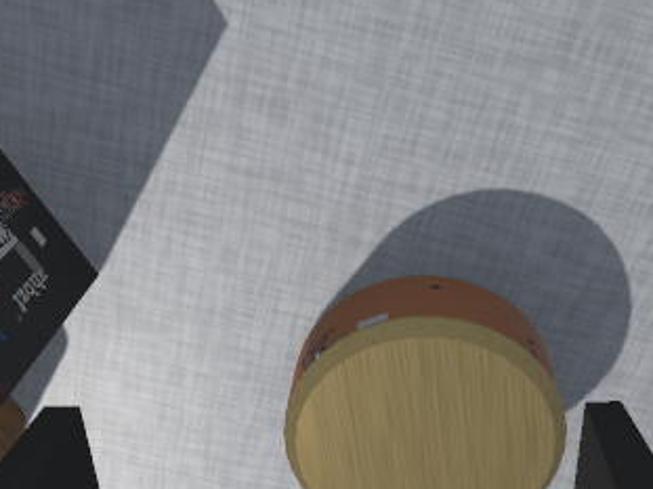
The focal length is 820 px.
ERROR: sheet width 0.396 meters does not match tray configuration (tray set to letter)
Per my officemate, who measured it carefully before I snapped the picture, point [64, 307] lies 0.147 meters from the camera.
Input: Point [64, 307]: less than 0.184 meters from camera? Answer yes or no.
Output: Yes.
